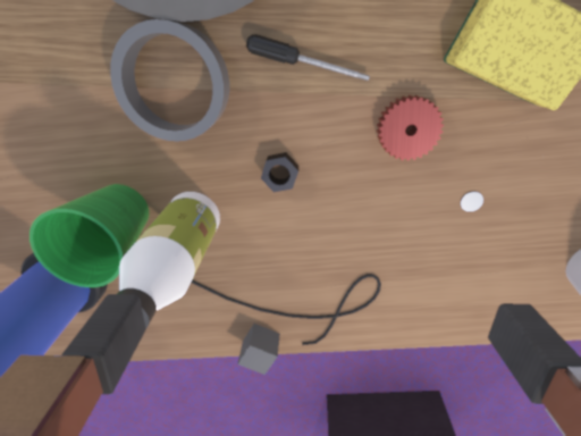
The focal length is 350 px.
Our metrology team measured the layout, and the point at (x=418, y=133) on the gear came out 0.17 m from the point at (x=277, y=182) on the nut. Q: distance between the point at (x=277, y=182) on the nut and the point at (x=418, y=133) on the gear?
0.17 m.
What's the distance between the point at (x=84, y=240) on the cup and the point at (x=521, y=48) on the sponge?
0.521 m.
